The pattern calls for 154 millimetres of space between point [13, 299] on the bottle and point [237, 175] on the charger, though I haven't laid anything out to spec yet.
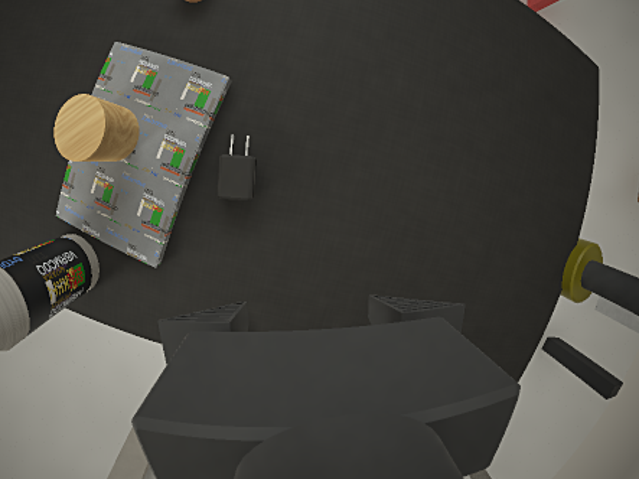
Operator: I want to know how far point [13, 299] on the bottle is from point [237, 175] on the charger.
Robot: Approximately 198 millimetres.
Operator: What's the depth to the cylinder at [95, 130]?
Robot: 164 millimetres, roughly.
